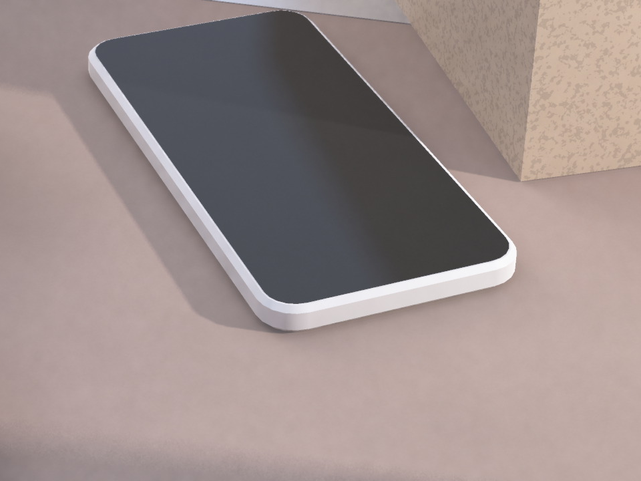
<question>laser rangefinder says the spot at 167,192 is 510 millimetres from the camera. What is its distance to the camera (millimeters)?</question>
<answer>510 millimetres.</answer>
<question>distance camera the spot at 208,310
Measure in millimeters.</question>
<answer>470 millimetres.</answer>
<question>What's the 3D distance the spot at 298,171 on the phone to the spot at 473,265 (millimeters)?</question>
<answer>55 millimetres.</answer>
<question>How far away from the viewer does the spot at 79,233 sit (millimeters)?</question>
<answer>493 millimetres.</answer>
